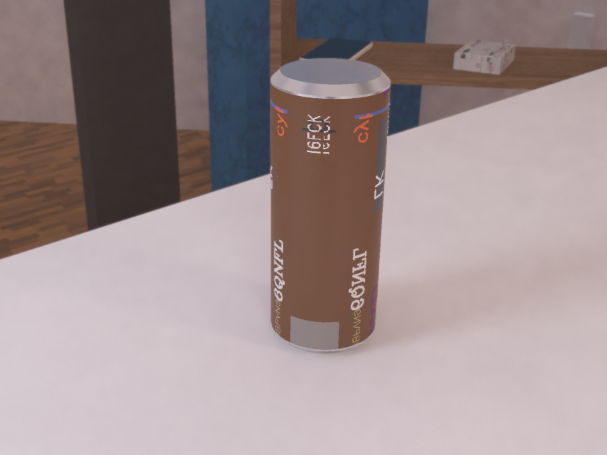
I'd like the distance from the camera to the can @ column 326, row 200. 14.2 inches
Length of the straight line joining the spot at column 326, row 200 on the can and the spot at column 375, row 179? 1 inch
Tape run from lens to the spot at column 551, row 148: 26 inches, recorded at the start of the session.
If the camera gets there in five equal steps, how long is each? 5.2 inches
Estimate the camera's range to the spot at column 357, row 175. 13.9 inches
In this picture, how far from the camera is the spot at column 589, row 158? 25.3 inches
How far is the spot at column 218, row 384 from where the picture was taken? 14.6 inches
